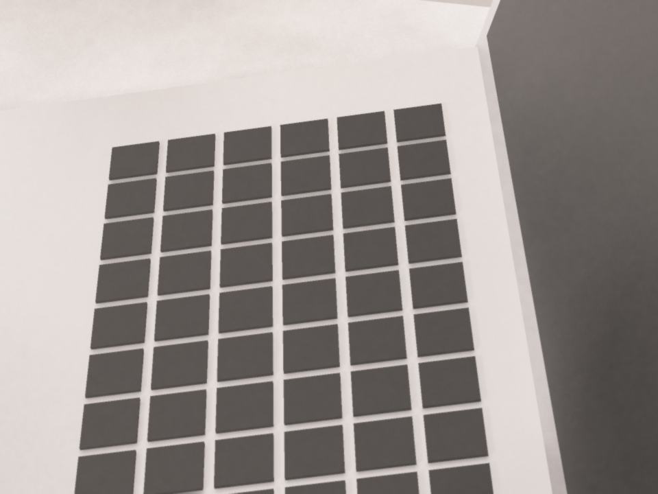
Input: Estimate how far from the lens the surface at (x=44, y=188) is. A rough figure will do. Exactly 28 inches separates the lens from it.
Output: 28 inches
